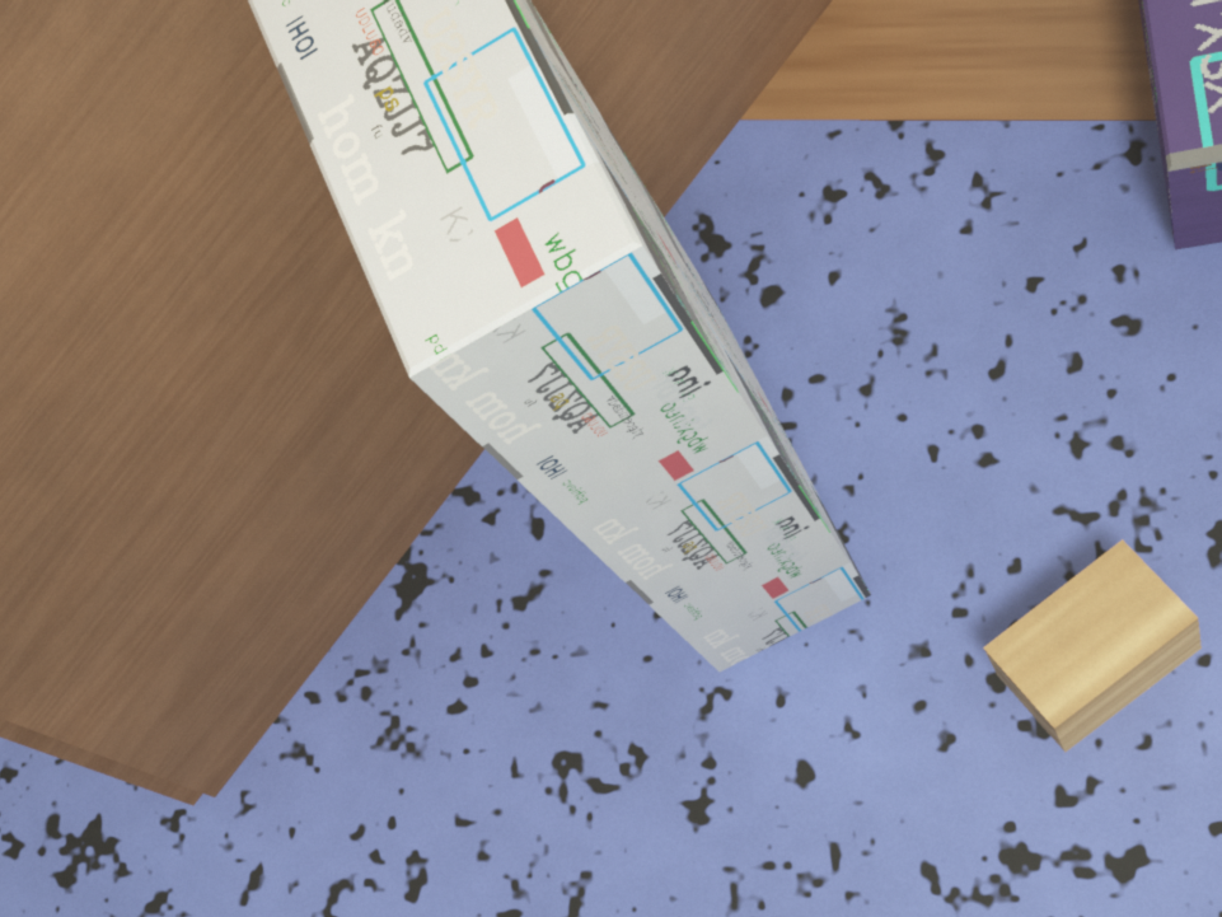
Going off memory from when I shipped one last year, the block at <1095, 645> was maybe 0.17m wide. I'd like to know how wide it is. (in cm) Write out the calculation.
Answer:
Depth ≈ 38.4 cm
Opposite edges: (1022, 702), (1169, 588)
Size in pixels = sqrt((1169 - 1022)^2 + (702 - 588)^2) = 186 px
Focal length ≈ 1890 px
Physical size = depth * size in pixels / focal length = 38.4 * 186 / 1890 = 3.8 cm
